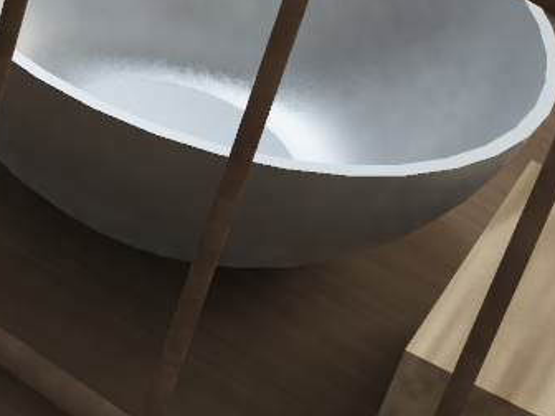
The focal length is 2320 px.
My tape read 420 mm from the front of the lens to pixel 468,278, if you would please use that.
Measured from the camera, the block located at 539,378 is 401 mm away.
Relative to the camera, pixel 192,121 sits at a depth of 502 mm.
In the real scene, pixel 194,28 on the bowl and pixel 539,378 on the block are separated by 154 mm, point to point.
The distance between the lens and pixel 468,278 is 420 mm.
